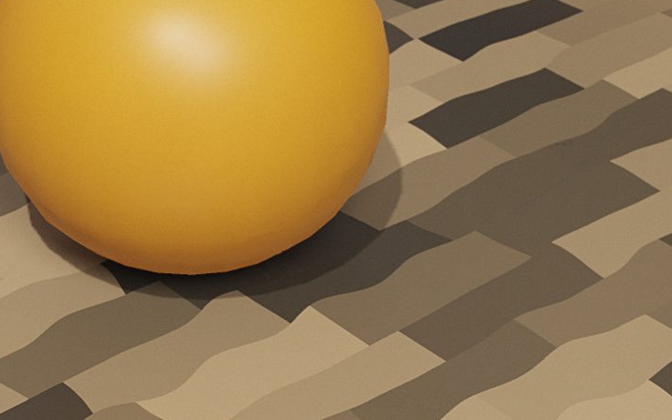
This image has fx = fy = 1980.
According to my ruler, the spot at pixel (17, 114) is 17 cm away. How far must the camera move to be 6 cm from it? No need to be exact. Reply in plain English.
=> It works out to 11 cm.
